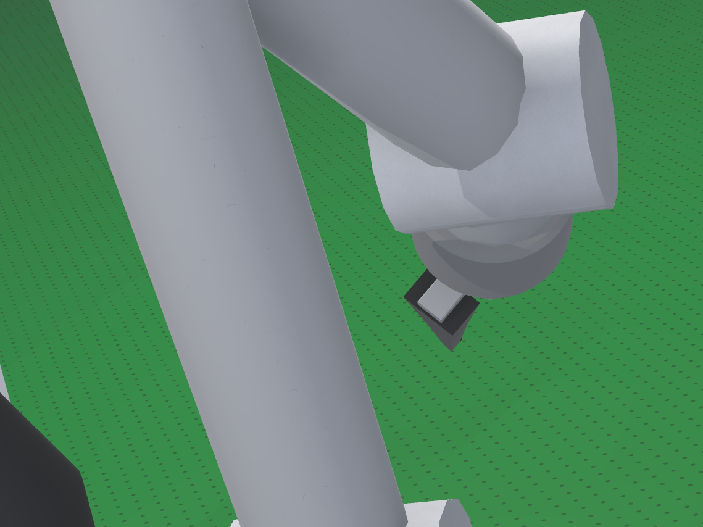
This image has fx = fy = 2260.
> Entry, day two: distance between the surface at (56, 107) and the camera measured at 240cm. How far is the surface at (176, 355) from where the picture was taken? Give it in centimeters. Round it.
159
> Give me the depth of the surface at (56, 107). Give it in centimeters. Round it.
240
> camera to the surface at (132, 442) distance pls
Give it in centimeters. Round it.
145
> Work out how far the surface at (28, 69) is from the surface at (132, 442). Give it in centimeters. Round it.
123
